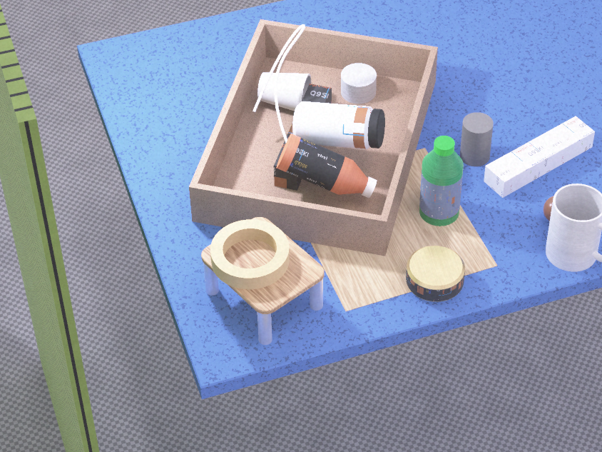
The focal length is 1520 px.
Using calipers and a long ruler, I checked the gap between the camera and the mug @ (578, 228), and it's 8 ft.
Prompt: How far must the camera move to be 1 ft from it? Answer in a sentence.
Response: That comes to 7 ft.

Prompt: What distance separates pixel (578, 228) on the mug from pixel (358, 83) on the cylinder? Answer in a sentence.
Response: It comes to 2 ft.

